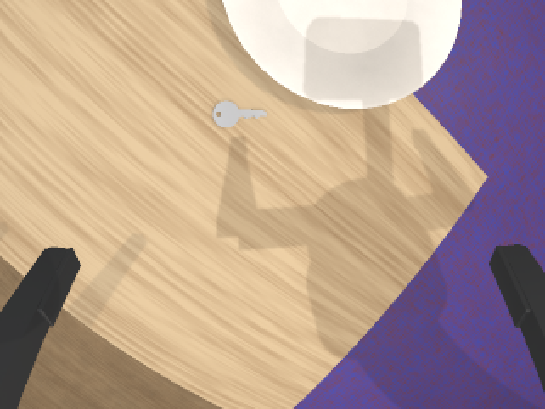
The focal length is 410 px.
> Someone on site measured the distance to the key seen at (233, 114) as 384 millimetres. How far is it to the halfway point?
That would be 192 millimetres.
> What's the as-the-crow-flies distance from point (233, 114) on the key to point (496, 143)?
It comes to 326 millimetres.
